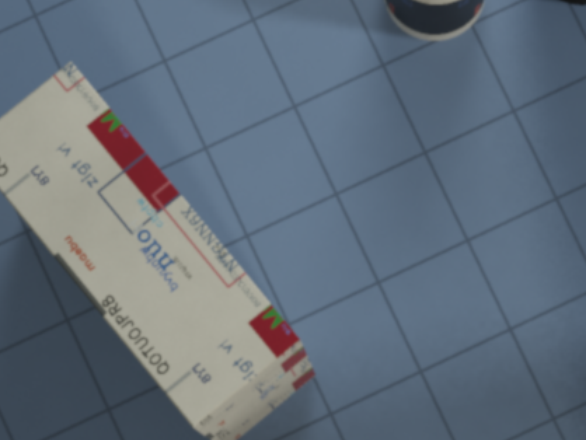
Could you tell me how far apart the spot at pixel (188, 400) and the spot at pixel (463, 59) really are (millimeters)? Straight line: 308 mm.
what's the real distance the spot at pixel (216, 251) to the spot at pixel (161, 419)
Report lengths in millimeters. Roughly 215 mm.
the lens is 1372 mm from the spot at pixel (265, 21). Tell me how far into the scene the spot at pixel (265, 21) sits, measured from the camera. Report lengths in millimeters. Using the given value, 1372 mm.
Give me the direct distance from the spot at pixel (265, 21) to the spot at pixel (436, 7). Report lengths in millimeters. Straight line: 121 mm.
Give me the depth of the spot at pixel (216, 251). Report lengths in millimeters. It's 1153 mm away.
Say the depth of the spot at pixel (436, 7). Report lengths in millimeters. The depth is 1287 mm.
